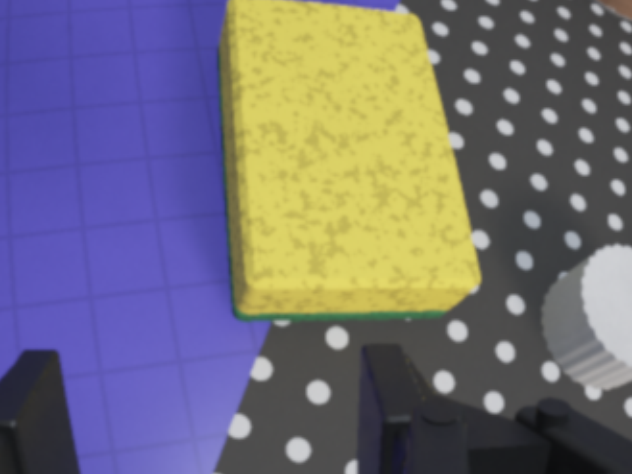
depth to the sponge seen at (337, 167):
19 centimetres
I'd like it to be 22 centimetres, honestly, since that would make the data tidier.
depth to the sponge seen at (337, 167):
19 centimetres
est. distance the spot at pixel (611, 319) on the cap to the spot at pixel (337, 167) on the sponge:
9 centimetres
